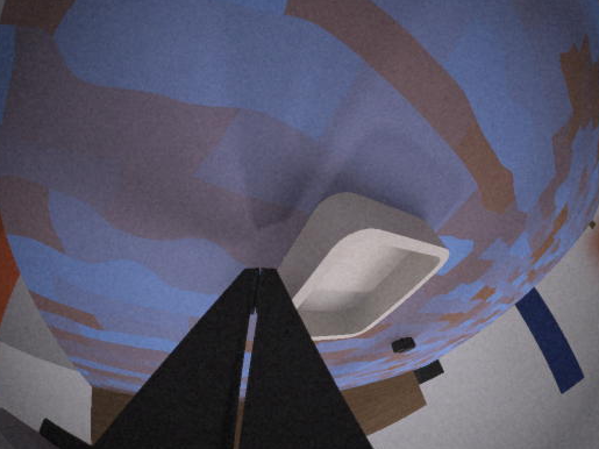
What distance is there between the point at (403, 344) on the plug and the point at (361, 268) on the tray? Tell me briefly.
My estimate is 222 millimeters.
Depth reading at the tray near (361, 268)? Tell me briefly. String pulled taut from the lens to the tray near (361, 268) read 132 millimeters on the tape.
That's 132 millimeters.
